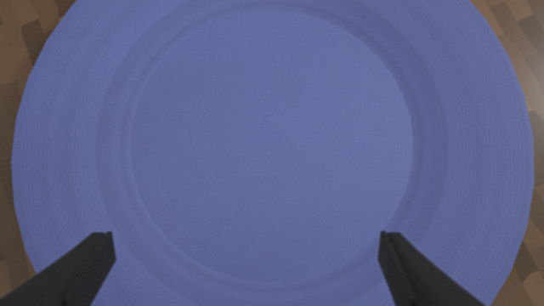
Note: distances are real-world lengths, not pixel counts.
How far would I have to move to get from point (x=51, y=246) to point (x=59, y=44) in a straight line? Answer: roughly 0.098 m
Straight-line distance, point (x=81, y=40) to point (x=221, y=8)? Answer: Straight line: 0.072 m.
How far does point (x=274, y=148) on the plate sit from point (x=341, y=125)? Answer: It's about 0.035 m.
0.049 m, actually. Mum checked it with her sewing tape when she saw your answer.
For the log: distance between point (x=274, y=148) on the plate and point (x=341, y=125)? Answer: From what you told me, 0.049 m.
